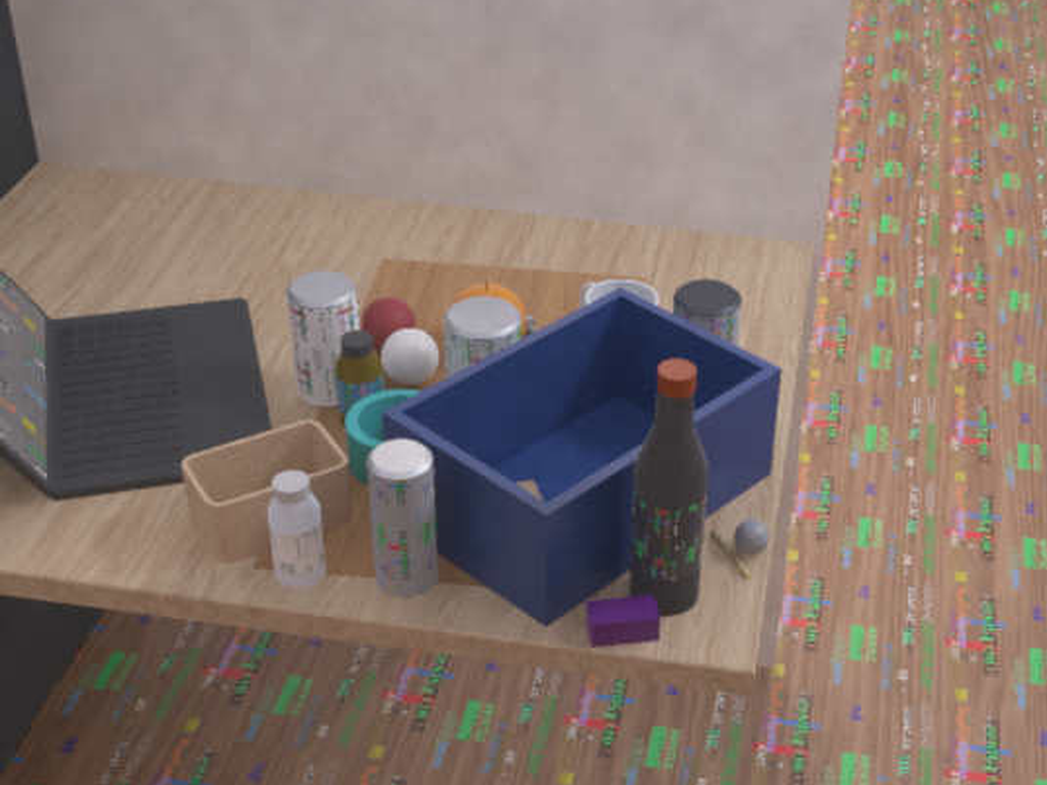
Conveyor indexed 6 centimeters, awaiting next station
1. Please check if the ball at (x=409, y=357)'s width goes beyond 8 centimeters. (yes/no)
no
